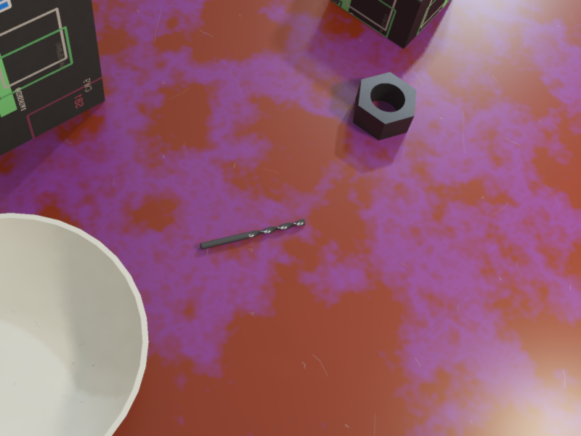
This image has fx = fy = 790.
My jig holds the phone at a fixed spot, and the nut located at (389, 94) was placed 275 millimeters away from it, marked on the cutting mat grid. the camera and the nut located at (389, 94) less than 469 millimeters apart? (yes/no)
Yes
